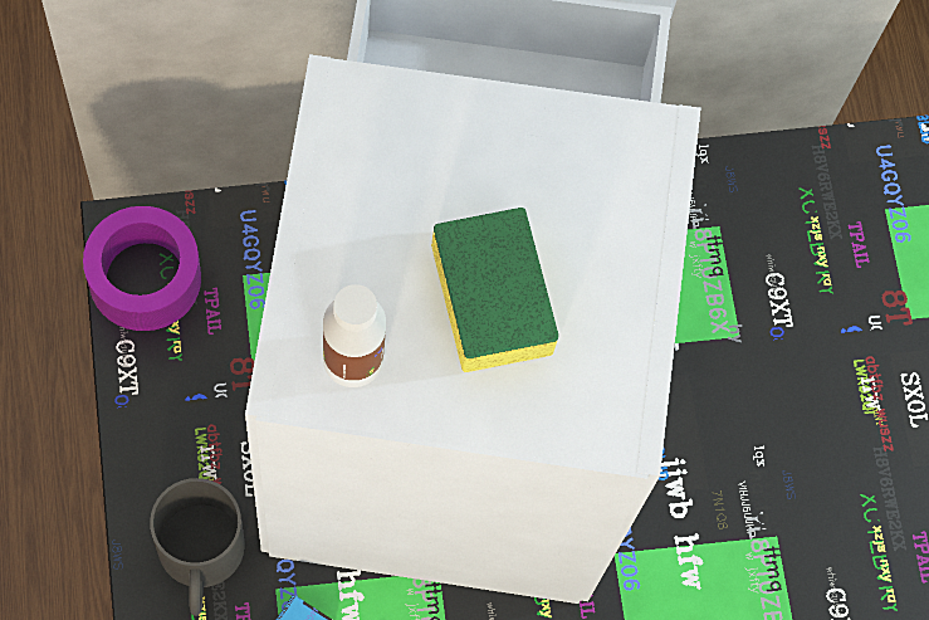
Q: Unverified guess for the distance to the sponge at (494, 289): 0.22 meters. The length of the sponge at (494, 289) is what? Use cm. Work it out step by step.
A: Depth ~ 141.3 cm
Opposite edges: (476, 216), (513, 362)
Size in pixels = sqrt((513 - 476)**2 + (362 - 216)**2) = 151 px
Focal length ~ 1910 px
Actual size = depth * size in pixels / focal length = 141.3 * 151 / 1910 = 11.2 cm
